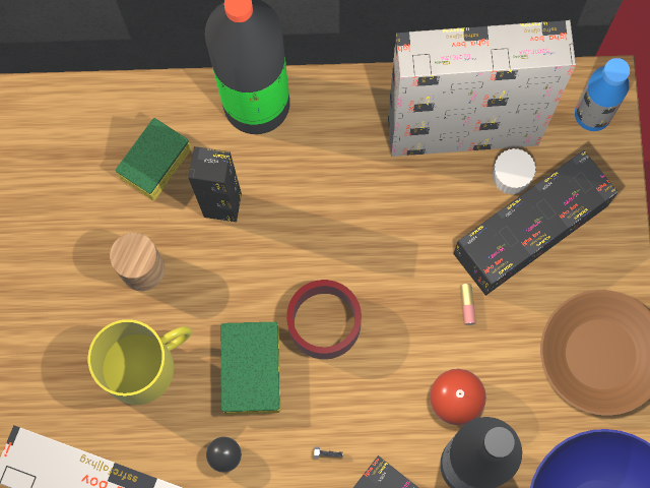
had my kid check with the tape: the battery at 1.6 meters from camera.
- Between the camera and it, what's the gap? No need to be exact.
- 1.6 meters
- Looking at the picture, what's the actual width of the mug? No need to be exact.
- 0.1 meters
